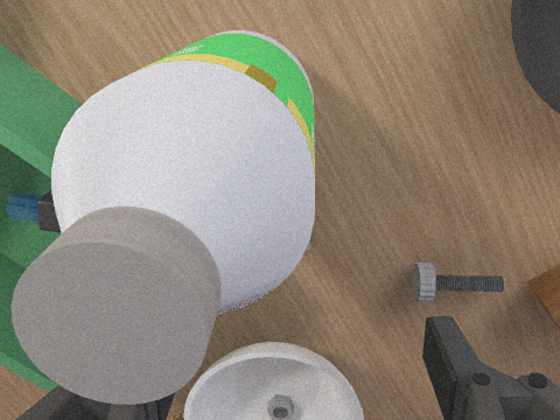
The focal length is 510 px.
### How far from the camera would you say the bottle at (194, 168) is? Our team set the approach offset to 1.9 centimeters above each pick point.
about 9.5 centimeters

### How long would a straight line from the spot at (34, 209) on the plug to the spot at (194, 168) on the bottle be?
about 16.6 centimeters

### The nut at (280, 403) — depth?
about 27.7 centimeters

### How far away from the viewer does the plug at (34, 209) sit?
about 23.1 centimeters

